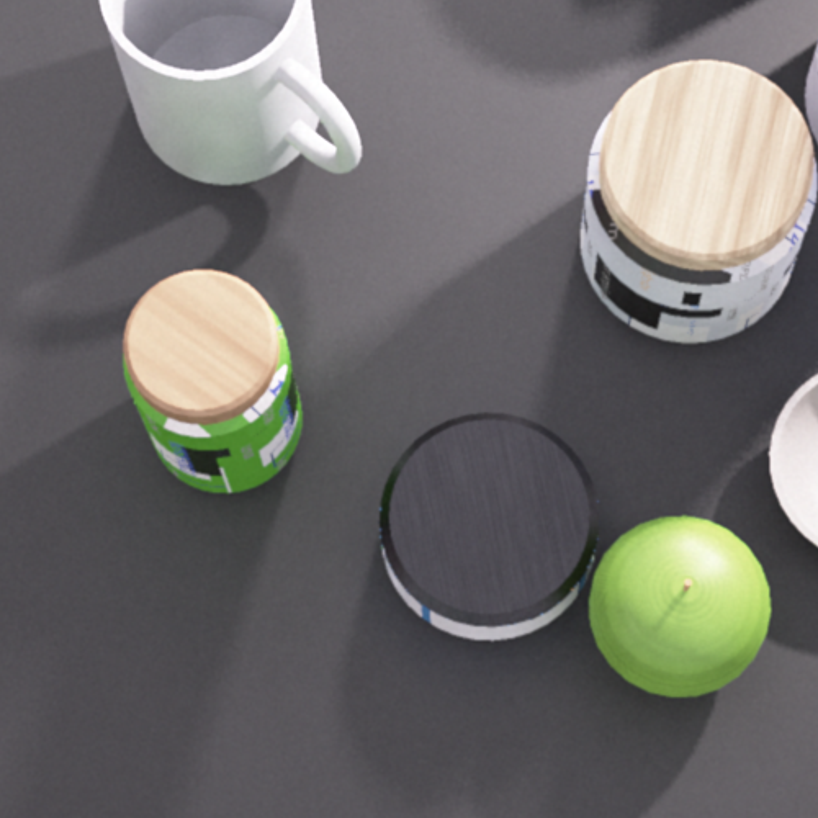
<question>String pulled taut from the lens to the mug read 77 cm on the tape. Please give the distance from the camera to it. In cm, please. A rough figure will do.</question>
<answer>77</answer>
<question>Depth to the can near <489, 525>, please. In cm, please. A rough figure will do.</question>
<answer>70</answer>
